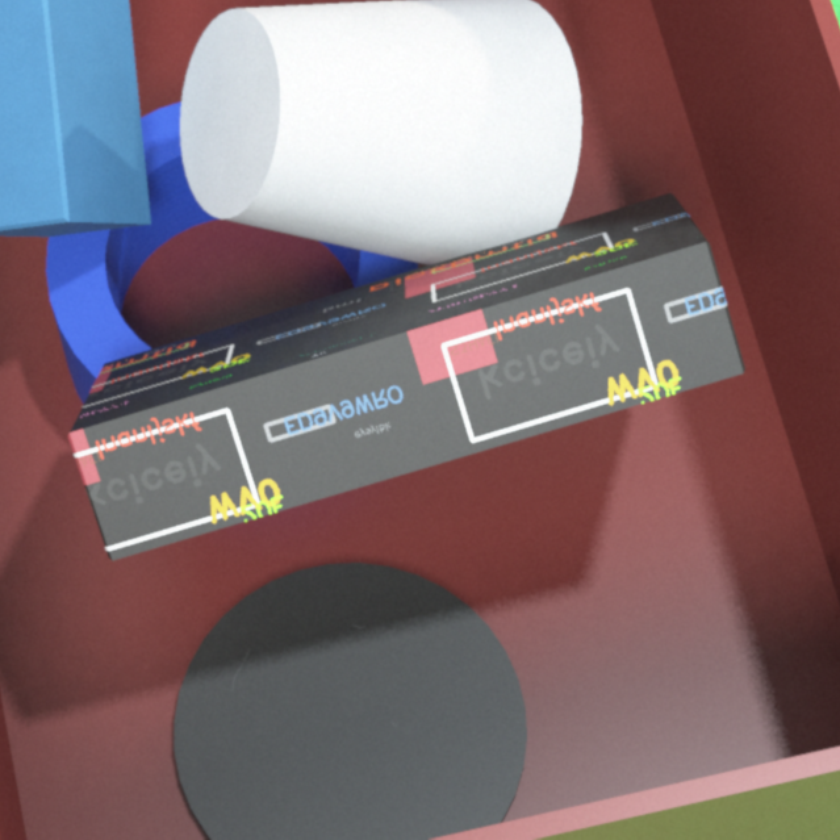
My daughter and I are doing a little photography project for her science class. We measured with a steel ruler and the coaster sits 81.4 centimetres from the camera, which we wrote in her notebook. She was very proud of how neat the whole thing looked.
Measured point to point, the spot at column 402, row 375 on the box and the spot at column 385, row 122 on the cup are 8.3 centimetres apart.
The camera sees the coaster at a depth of 81.4 centimetres.
